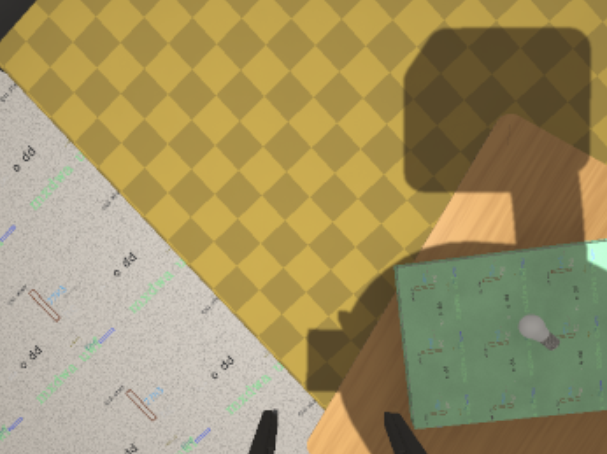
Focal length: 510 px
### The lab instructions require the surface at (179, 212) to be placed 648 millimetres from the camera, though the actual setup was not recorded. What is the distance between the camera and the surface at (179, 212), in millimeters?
Approx. 464 millimetres

